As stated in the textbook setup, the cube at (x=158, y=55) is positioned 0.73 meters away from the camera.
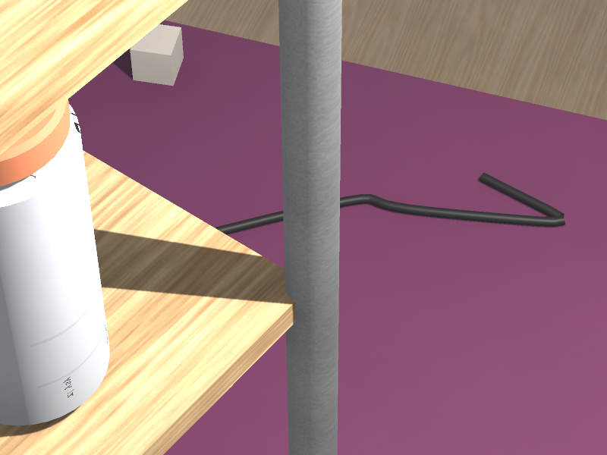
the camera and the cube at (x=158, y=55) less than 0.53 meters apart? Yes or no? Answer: no
